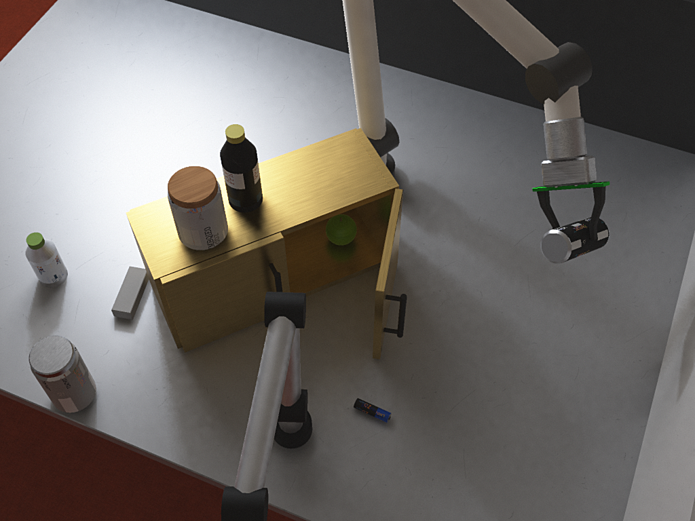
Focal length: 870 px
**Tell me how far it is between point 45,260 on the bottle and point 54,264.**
Roughly 0.1 ft.

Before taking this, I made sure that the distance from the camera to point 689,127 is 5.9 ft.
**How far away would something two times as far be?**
11.8 ft.

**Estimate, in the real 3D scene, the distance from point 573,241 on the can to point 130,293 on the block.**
Roughly 2.7 ft.

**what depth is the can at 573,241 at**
Roughly 4.3 ft.

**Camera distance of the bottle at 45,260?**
Roughly 5.2 ft.

